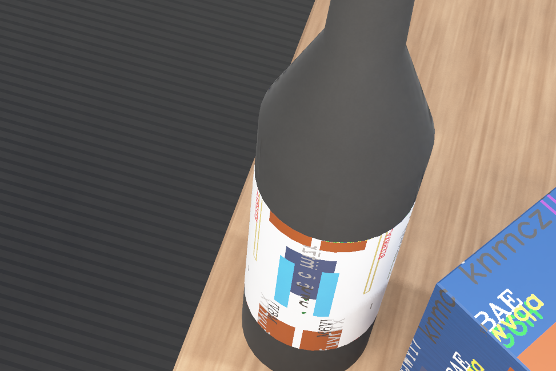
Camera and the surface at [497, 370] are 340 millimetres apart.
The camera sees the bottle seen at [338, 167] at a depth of 324 millimetres.
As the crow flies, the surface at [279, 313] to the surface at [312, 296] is 27 millimetres.
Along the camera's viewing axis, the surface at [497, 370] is 340 millimetres out.
